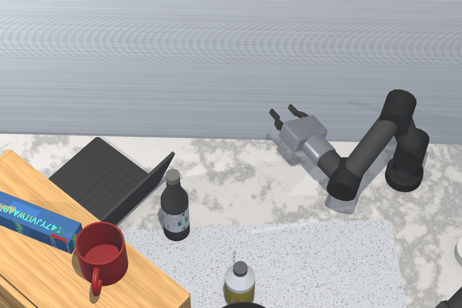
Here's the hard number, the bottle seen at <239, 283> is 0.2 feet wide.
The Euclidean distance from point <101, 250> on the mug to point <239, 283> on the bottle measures 1.4 feet.
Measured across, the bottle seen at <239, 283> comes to 0.2 feet.
